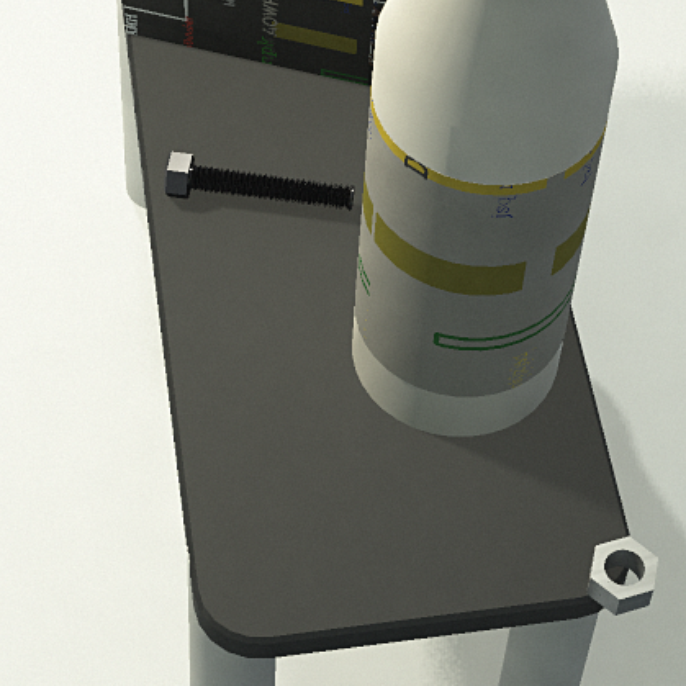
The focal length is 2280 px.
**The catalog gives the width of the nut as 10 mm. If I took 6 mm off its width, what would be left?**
4 mm

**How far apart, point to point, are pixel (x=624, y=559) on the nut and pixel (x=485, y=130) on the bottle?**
86 mm

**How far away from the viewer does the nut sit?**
371 mm

